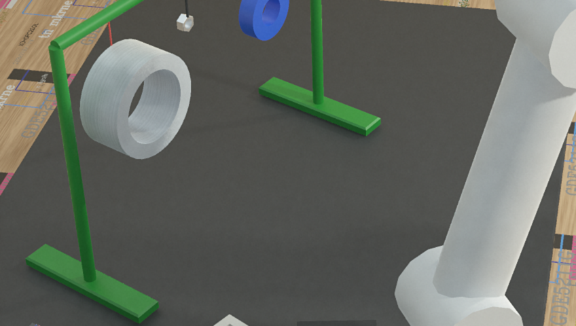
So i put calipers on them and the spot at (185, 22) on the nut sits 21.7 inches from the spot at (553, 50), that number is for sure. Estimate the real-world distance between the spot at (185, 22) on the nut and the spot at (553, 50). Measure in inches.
21.7 inches.
